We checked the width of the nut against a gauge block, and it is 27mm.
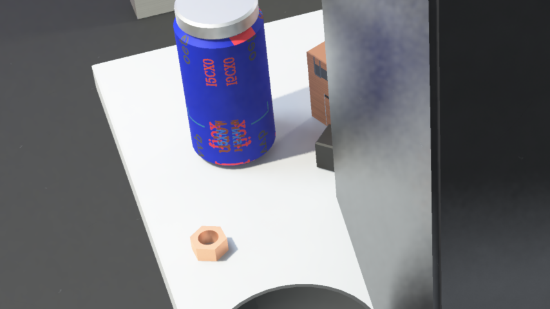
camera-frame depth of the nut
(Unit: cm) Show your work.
Real span ≈ 2.7 cm (given)
Opposite edges: (190, 243), (227, 243)
Apparent span = 227 − 190 = 37 px
Focal length ≈ 1420 px
Distance = focal length × real span / apparent span = 1420 × 2.7 / 37 = 103.6 cm
